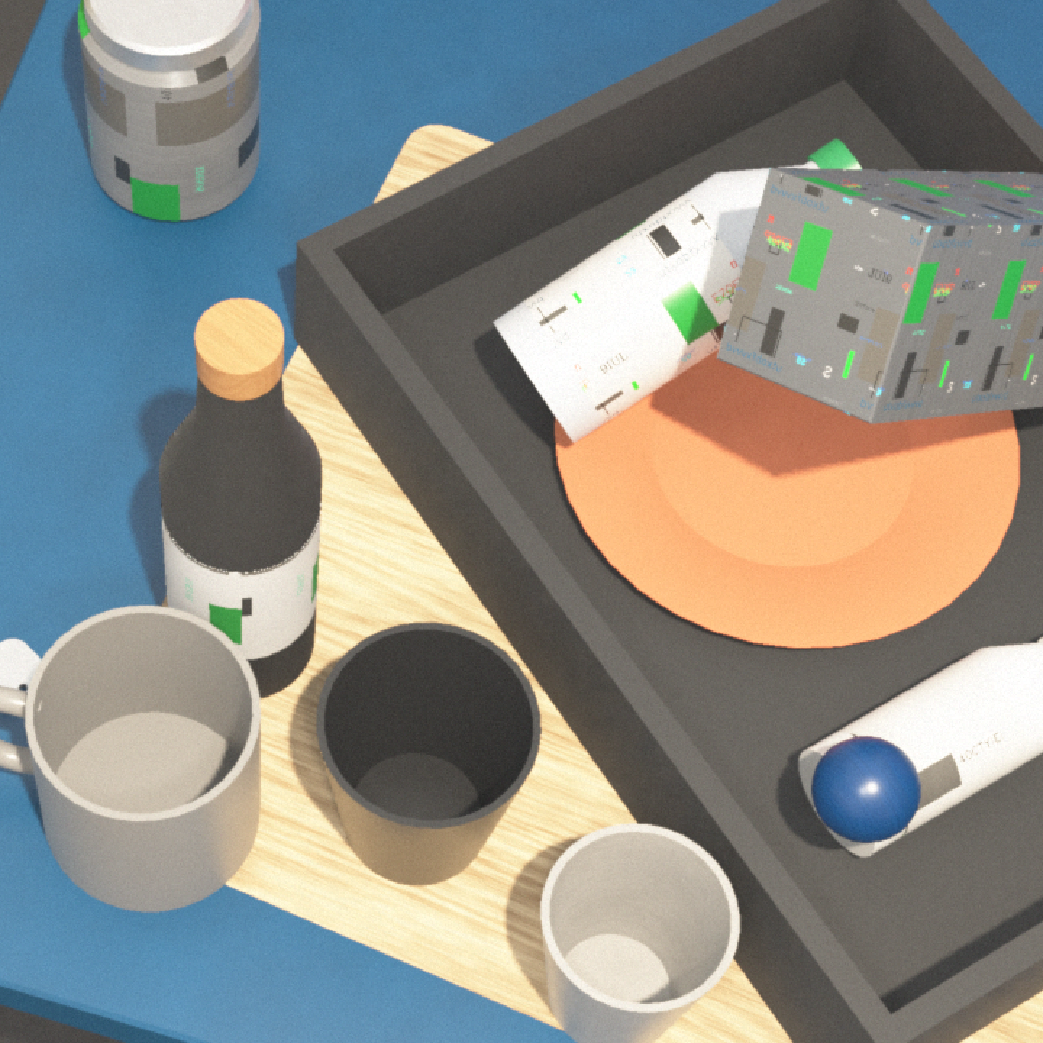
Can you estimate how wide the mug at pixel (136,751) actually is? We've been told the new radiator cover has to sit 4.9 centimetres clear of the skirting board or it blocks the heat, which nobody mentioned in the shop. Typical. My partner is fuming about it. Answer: 9.9 centimetres
